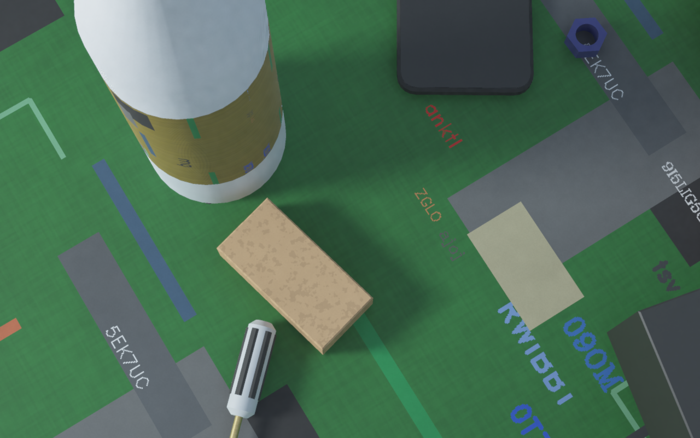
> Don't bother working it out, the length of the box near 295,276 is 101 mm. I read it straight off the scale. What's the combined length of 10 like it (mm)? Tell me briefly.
That would be 1010 mm.
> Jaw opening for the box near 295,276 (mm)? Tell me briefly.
50 mm
